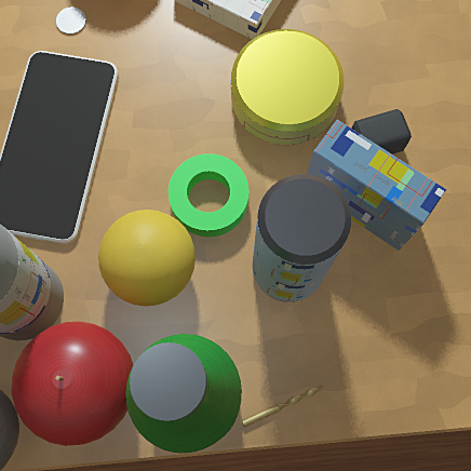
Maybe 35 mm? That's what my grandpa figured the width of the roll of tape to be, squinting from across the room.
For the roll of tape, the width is 58 mm.
